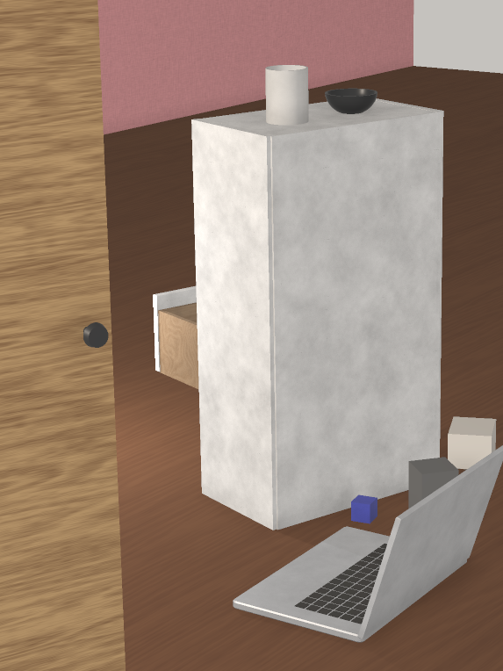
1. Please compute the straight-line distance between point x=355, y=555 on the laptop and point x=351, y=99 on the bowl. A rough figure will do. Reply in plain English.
The distance is about 73 centimetres.
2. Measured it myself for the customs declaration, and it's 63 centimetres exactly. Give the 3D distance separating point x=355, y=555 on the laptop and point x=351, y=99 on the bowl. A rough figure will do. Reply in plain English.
63 centimetres, as you mentioned.
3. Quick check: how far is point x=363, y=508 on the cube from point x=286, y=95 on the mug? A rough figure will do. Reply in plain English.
I get 59 centimetres.
